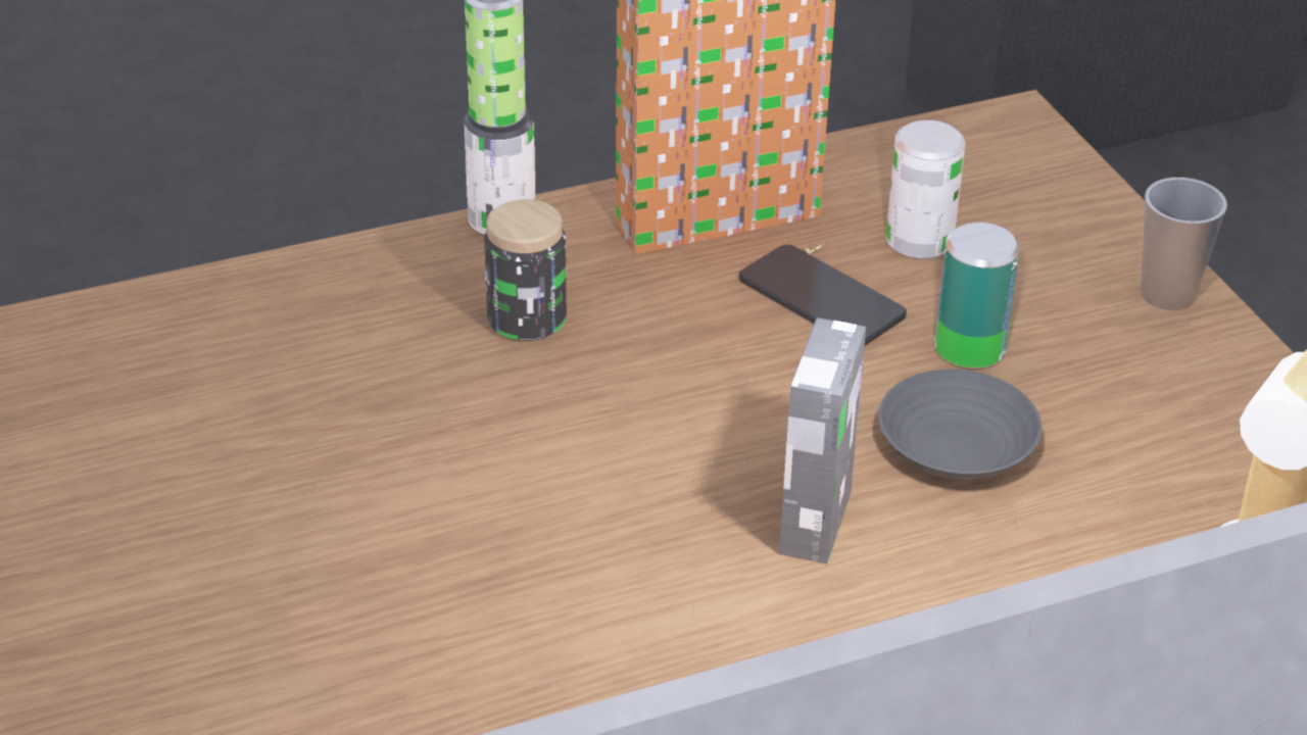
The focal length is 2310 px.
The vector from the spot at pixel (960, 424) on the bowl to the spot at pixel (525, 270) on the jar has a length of 0.41 meters.
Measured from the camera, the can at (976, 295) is 2.05 meters away.
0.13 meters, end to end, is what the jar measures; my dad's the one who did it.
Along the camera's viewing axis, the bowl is 2.06 meters out.
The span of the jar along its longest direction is 0.13 meters.
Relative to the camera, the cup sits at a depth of 2.14 meters.
